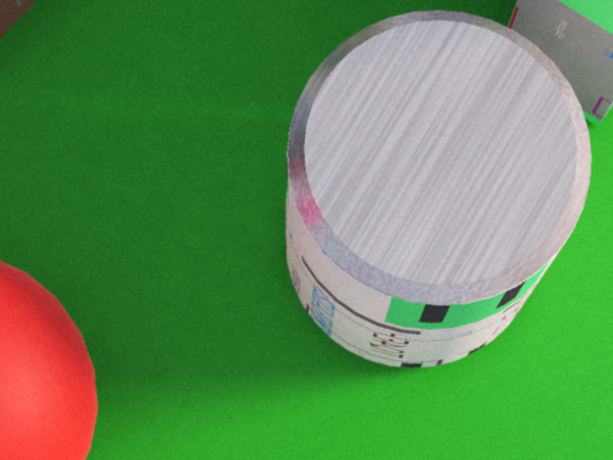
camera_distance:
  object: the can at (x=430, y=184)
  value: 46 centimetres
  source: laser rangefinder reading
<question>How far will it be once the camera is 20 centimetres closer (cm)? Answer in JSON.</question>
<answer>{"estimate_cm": 26}</answer>
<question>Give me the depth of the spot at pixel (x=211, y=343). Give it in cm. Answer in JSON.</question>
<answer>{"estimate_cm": 56}</answer>
